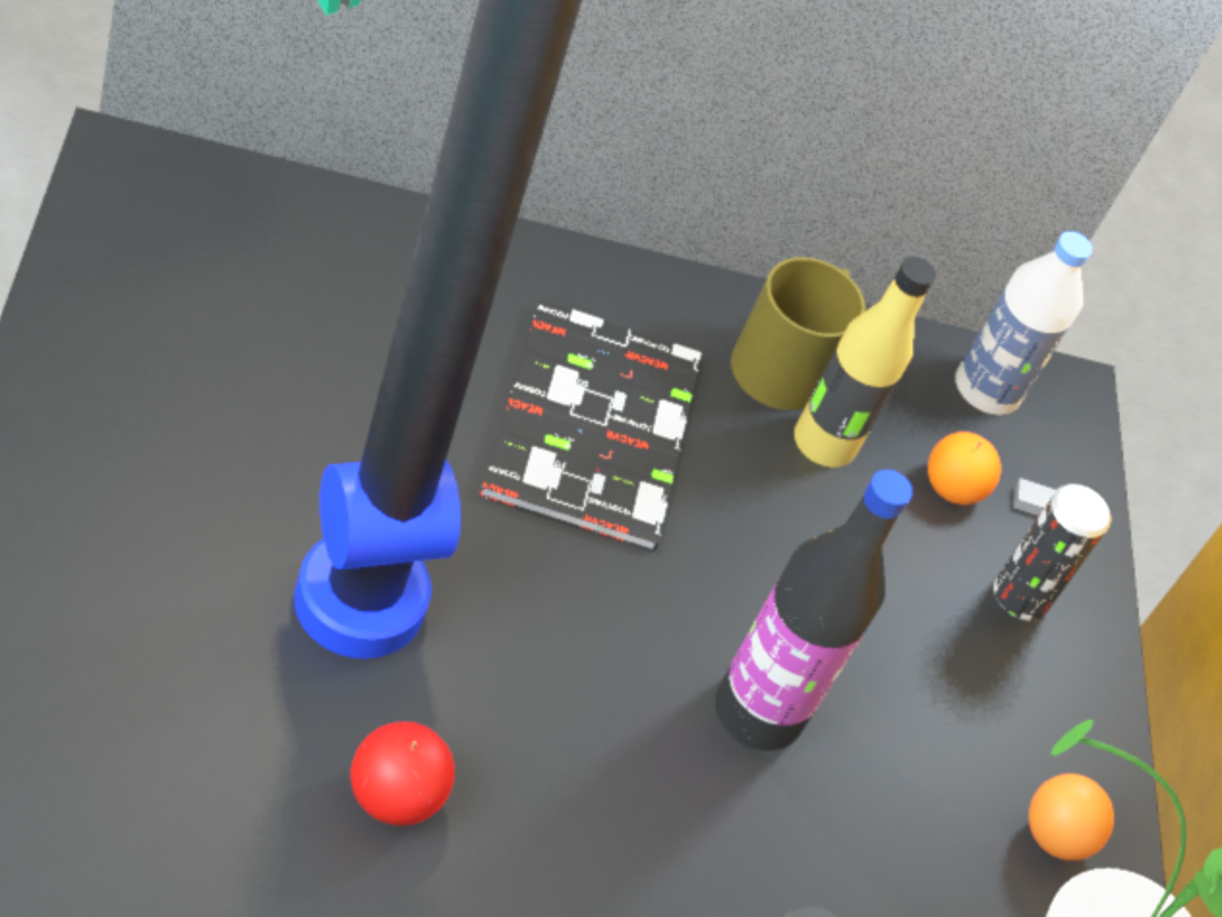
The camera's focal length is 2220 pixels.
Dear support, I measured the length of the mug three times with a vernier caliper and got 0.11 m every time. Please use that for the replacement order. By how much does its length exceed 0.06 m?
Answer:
0.05 m
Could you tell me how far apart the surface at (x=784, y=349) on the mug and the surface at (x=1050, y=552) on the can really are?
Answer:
0.23 m
